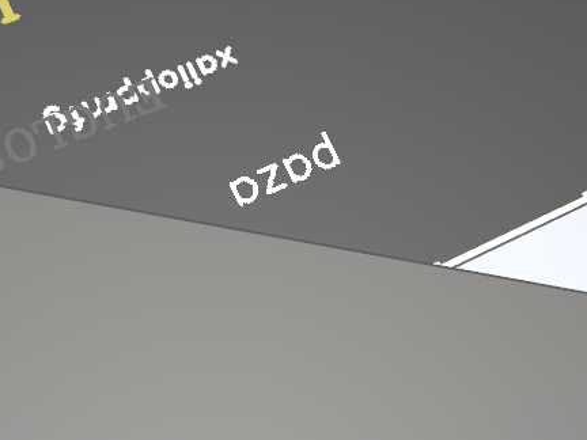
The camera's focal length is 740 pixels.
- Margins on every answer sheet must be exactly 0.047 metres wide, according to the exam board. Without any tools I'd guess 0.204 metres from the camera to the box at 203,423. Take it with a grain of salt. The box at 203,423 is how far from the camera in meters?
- 0.147 metres
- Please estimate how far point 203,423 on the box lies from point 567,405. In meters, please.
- 0.077 metres
